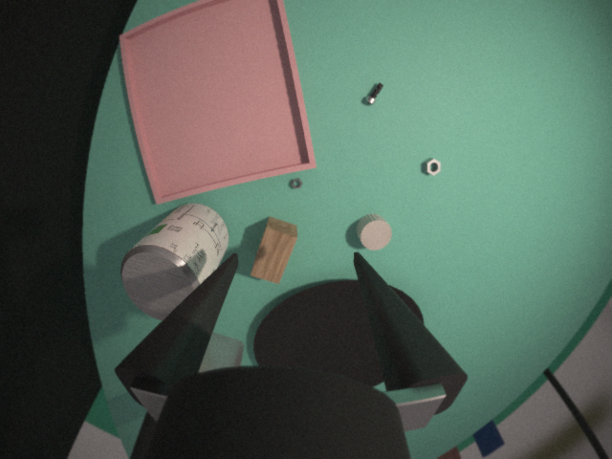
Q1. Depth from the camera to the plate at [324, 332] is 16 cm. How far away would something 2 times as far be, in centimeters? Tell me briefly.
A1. That would be 32 cm.

